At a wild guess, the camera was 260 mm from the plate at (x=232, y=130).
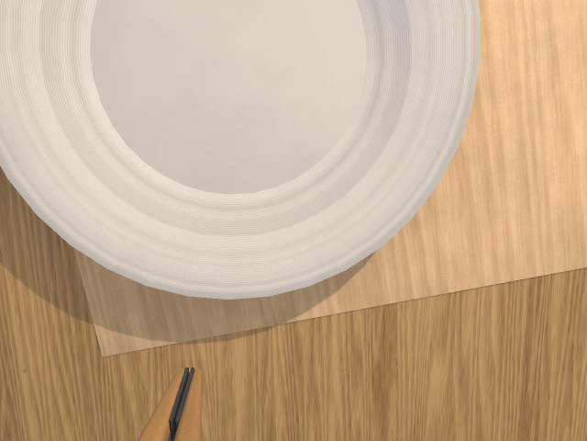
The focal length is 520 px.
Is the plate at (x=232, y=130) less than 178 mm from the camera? No.
